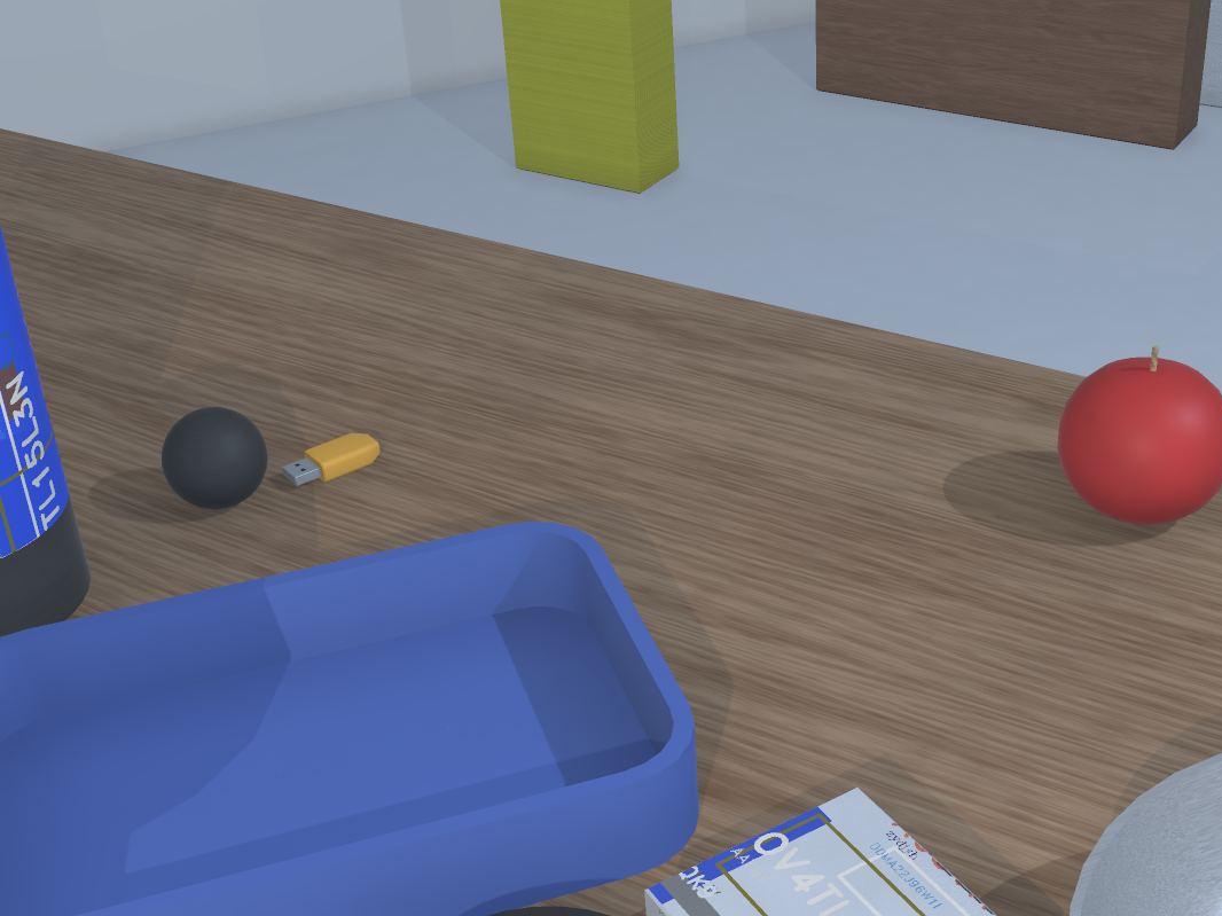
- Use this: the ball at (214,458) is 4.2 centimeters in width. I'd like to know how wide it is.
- 4.2 centimeters.
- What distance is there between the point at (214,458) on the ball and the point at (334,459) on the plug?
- 5.7 centimeters.
